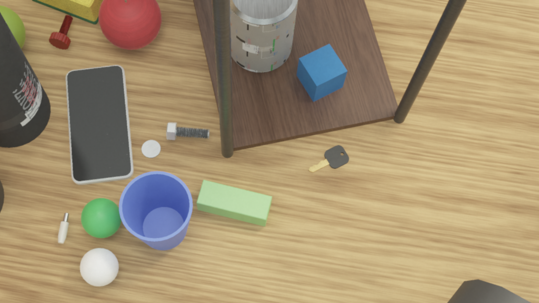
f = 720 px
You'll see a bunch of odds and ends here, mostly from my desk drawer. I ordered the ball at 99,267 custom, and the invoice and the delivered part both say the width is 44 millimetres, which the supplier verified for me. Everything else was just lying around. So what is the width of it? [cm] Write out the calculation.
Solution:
True span = 4.4 cm (your figure)
There's nothing to calculate: the width is 4.4 cm.
